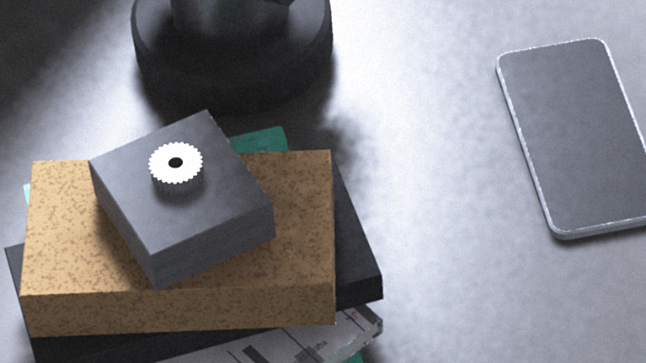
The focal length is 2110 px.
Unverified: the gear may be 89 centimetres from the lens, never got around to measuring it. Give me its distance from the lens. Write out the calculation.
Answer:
Physical size ≈ 2.9 cm
Edges: (150, 172), (202, 165)
Size in the image = √((202 - 150)² + (172 - 165)²) = 52 px
Depth = focal length × physical size / size in the image = 2110 × 2.9 / 52 = 117.7 cm
